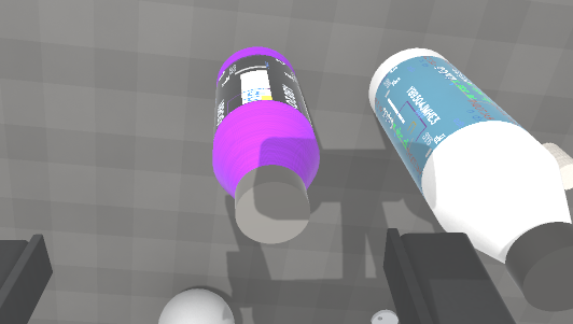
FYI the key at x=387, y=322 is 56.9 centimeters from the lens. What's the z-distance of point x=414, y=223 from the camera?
51 centimeters.
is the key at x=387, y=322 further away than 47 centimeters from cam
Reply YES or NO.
YES.
